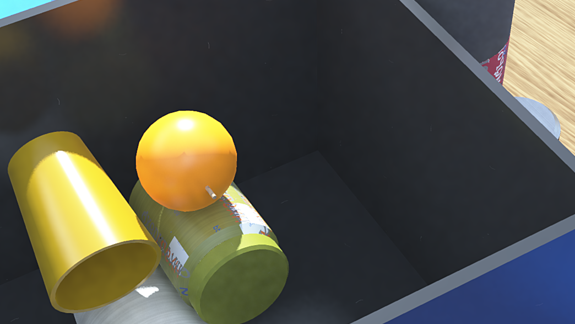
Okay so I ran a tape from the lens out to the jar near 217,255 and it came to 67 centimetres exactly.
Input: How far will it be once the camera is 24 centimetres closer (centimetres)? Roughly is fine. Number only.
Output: 43
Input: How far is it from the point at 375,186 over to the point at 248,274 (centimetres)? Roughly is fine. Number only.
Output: 17
